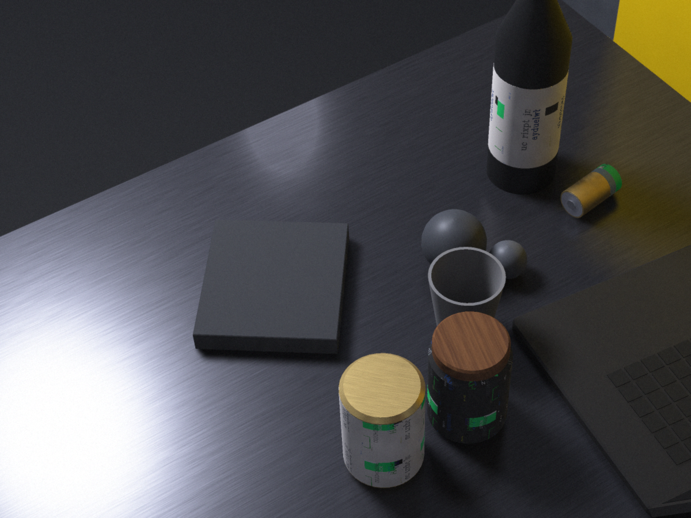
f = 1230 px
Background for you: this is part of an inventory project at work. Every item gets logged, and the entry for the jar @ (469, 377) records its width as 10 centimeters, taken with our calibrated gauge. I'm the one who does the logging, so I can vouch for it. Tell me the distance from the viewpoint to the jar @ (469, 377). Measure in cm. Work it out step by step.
Real size = 10.0 cm (your figure)
Edge pixels: (428, 373), (509, 381)
Size in pixels = √((509 - 428)² + (381 - 373)²) = 81 px
Depth = focal length × real size / size in pixels = 1230 × 10.0 / 81 = 151.9 cm
